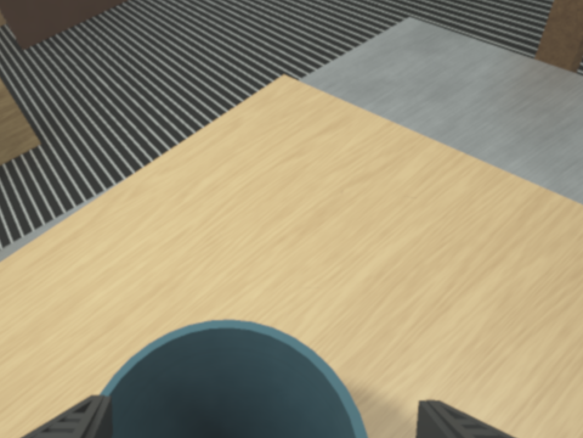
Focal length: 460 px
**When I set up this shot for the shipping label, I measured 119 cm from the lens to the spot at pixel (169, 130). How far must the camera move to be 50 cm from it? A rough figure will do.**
69 cm

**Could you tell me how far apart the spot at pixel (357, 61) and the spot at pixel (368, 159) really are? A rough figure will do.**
10 cm

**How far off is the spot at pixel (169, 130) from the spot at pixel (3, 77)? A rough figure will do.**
84 cm

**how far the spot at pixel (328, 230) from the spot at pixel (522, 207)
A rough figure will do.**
8 cm

